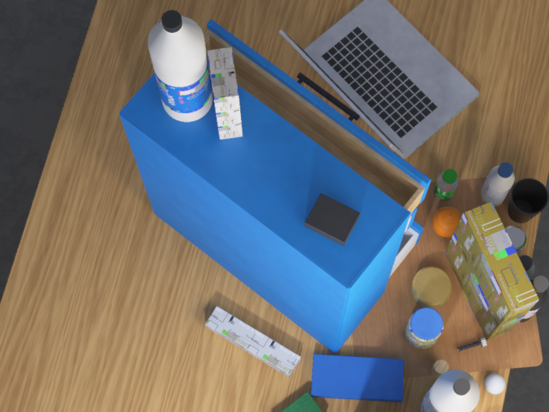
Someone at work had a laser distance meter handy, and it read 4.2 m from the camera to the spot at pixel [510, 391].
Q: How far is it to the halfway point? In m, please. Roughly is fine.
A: 2.1 m
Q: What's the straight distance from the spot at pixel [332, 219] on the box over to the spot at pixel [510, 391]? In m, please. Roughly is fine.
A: about 1.9 m
